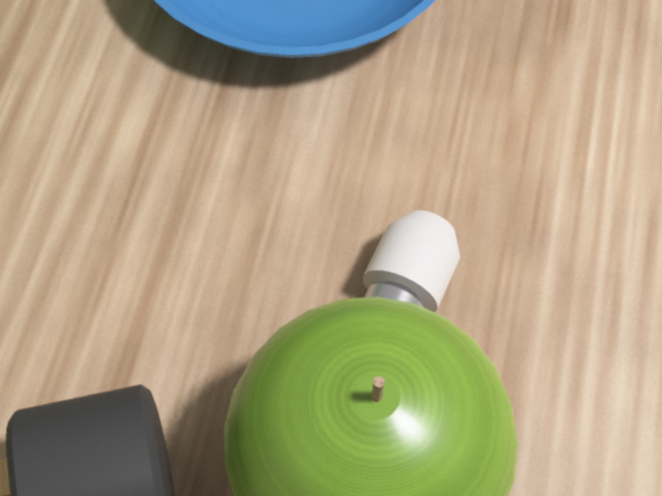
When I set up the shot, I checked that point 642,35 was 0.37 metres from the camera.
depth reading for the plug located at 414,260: 0.307 metres
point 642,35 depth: 0.37 metres
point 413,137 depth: 0.351 metres
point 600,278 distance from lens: 0.33 metres
